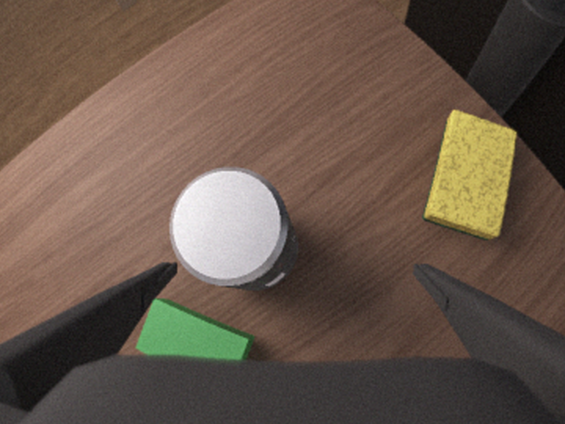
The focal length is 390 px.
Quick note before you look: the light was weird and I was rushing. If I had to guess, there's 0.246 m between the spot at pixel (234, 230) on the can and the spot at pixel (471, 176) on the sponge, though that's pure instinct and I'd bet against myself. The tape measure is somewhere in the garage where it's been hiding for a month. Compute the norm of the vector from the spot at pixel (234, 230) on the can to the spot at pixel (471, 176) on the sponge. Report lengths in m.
0.207

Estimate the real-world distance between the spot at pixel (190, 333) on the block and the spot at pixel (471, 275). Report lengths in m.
0.238

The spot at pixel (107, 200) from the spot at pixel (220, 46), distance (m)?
0.2

